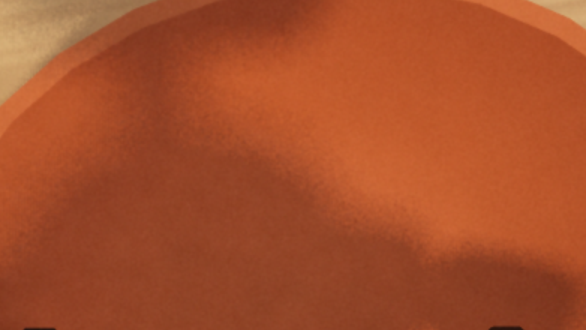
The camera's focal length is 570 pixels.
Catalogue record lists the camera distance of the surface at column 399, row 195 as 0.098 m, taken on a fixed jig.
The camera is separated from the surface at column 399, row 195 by 0.098 m.
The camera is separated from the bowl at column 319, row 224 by 0.098 m.
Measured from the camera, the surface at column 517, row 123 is 0.085 m away.
